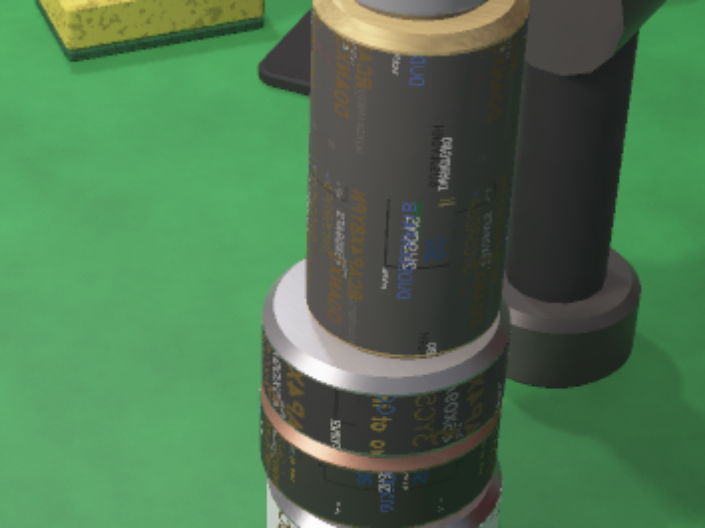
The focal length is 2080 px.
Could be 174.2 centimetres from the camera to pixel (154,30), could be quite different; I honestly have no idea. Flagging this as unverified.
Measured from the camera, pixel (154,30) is 104.3 centimetres away.
